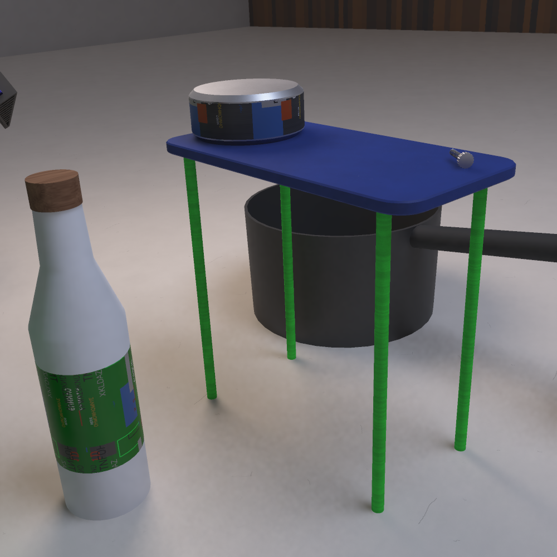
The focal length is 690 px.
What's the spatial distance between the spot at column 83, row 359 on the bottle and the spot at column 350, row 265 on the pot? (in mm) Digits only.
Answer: 285
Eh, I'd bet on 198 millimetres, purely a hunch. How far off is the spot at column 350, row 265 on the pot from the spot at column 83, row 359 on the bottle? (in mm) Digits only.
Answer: 285
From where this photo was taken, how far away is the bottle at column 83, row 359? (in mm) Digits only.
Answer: 418
